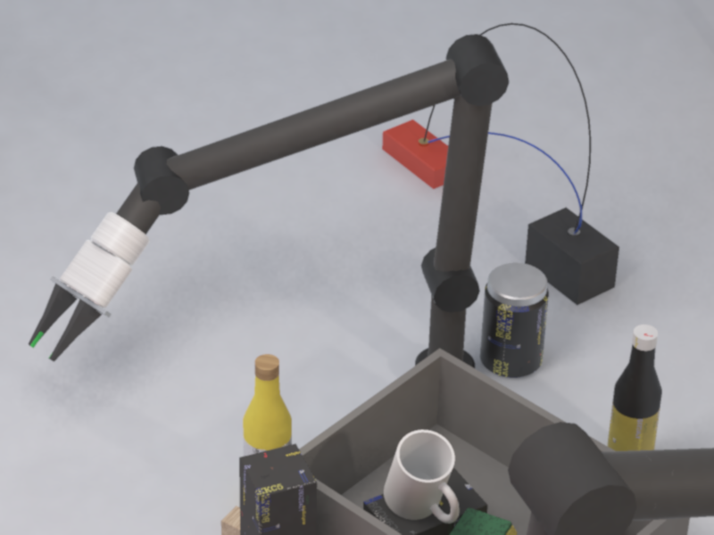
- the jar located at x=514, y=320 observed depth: 10 ft
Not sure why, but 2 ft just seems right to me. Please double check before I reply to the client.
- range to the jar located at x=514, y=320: 10 ft
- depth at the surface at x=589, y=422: 10 ft
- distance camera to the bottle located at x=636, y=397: 9 ft
